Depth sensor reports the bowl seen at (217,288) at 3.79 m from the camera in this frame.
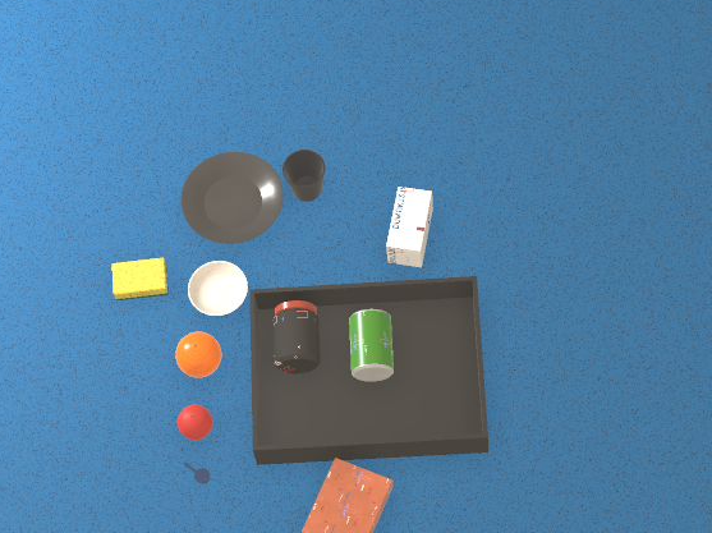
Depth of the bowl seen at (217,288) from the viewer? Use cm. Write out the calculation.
Distance from the camera = 379.0 cm, as given
So the depth is 379.0 cm.
